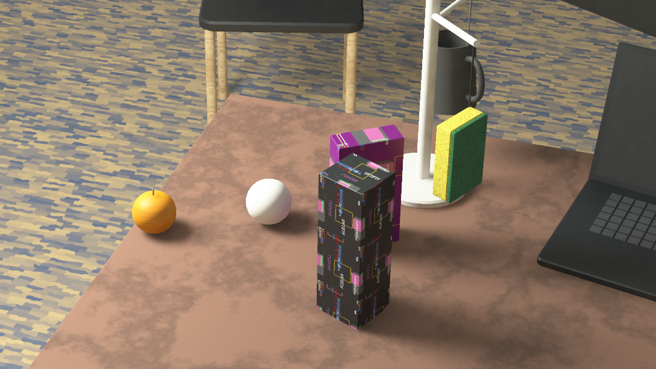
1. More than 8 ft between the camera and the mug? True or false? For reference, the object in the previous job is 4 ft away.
False
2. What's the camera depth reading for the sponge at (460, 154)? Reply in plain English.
Around 6 ft.
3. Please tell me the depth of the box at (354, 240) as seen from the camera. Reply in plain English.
About 6 ft from the camera.
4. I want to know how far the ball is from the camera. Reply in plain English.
Approximately 6 ft.
